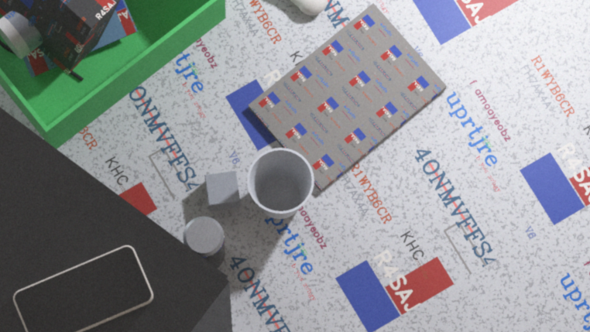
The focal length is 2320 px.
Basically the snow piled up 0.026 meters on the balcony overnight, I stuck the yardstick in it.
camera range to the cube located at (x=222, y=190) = 3.11 meters
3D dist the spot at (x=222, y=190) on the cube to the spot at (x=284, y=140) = 0.12 meters
